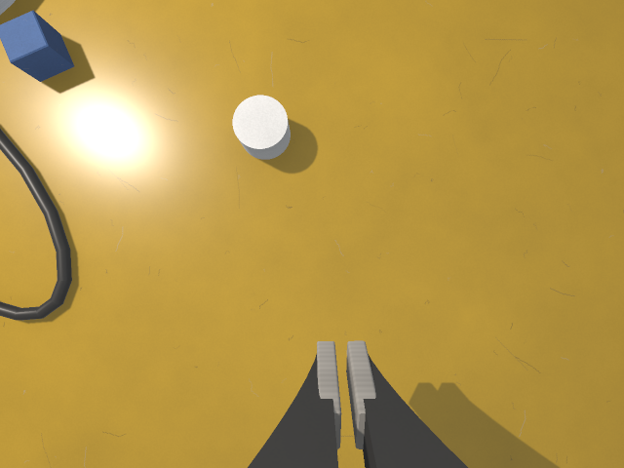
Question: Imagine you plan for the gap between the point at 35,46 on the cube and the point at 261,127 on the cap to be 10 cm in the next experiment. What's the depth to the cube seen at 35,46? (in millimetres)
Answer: 178 millimeters

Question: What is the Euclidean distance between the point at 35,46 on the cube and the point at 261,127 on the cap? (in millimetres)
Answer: 119 millimeters

